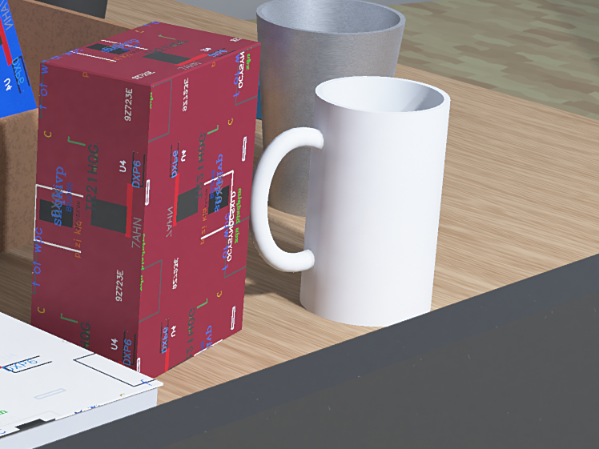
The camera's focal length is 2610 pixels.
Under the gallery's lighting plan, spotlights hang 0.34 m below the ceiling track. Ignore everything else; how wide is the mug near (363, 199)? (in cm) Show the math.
Distance from the camera ≈ 132.2 cm
Opposite edges: (251, 189), (440, 207)
Size in the image = sqrt((440 - 251)^2 + (207 - 189)^2) = 190 px
Actual size = distance from the camera * size in the image / focal length = 132.2 * 190 / 2610 = 9.6 cm
